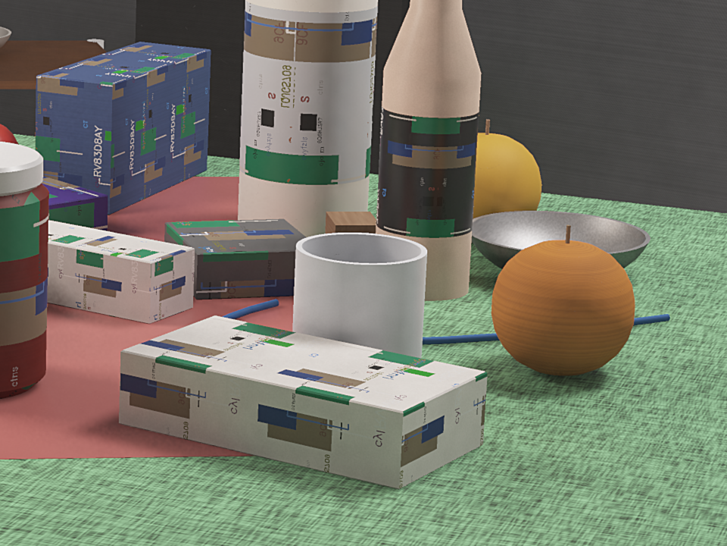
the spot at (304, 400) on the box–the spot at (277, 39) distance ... 1.6 feet
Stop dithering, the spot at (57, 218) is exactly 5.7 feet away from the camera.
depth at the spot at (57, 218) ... 5.7 feet
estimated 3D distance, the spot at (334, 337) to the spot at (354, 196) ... 1.3 feet
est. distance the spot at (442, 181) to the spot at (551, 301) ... 0.6 feet
